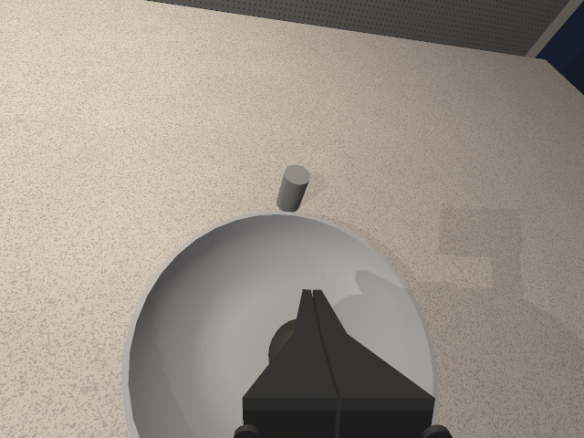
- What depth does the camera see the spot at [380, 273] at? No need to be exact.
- ~22 cm
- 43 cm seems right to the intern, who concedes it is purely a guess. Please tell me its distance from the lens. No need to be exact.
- ~22 cm
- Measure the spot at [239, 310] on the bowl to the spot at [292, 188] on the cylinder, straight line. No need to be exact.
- ~10 cm
